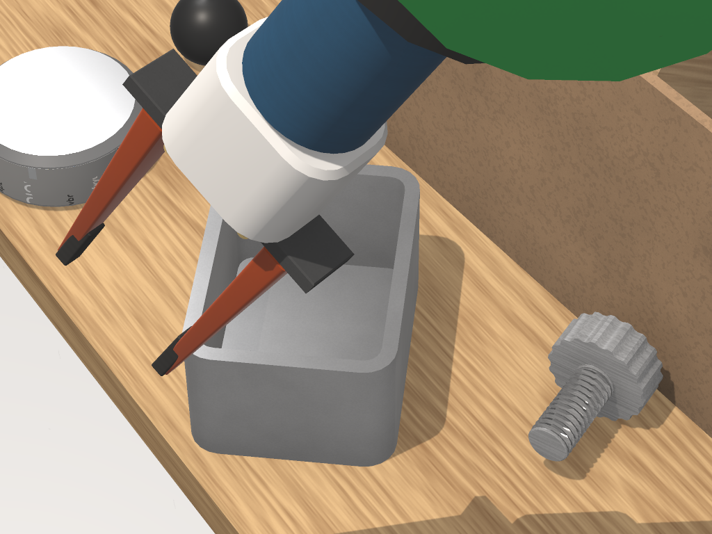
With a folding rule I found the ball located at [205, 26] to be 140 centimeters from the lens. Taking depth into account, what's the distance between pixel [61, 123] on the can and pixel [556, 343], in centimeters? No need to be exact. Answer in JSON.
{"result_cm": 32}
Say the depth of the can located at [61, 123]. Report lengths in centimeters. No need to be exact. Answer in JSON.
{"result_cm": 134}
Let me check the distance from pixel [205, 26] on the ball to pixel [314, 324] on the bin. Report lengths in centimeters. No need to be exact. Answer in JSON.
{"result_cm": 22}
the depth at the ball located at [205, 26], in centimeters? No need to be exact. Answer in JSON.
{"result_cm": 140}
